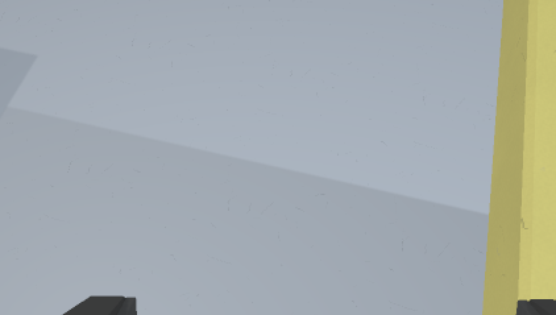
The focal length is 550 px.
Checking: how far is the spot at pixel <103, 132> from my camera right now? Approx. 125.2 cm
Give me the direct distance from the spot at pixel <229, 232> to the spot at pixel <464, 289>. Approx. 47.5 cm
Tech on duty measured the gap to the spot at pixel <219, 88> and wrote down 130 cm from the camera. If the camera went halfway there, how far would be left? 65 cm
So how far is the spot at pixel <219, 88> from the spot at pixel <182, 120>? Approx. 12 cm
